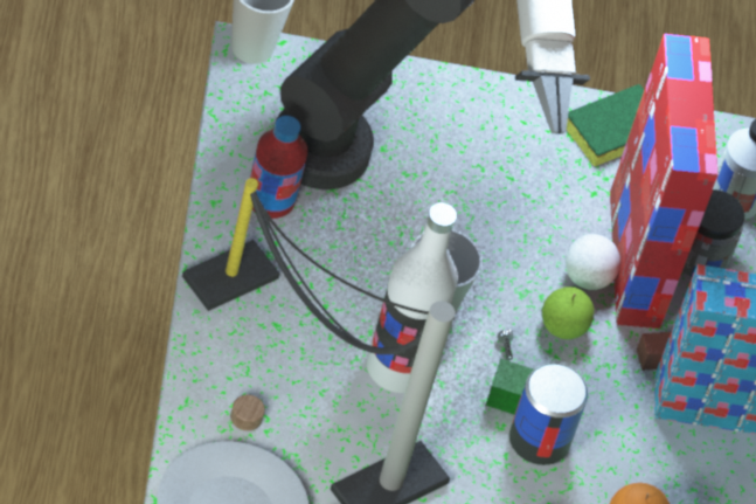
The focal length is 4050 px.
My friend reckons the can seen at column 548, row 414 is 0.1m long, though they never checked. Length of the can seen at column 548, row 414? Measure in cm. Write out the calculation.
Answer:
Distance ≈ 471.7 cm
Endpoints: (531, 462), (565, 367)
Size in the image = √((565 - 531)² + (462 - 367)²) = 101 px
Physical size = distance · size in the image / focal length = 471.7 · 101 / 4050 = 11.8 cm
